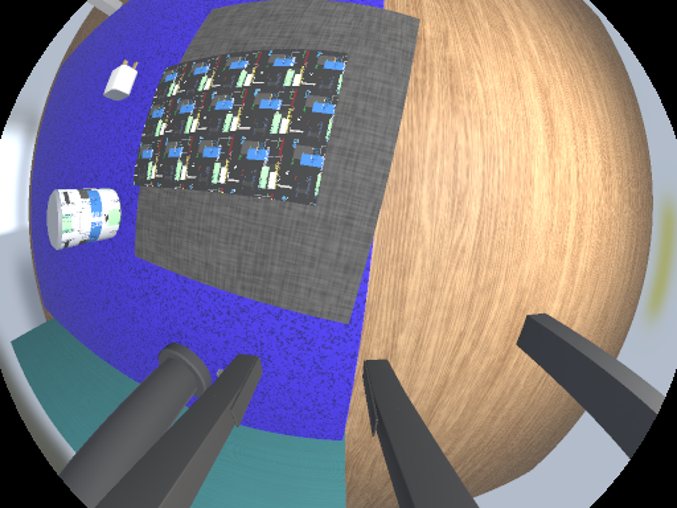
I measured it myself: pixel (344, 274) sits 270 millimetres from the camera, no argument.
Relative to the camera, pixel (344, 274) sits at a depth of 270 millimetres.
